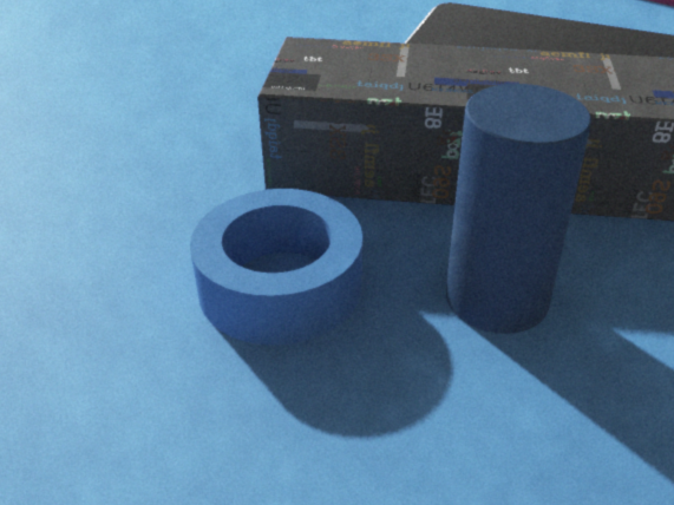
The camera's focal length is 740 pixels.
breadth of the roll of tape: 5 cm.
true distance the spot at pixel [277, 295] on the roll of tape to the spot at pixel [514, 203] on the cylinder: 7 cm.
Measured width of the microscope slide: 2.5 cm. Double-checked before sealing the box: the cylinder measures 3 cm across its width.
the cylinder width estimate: 3 cm.
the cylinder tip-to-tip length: 7 cm.
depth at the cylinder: 19 cm.
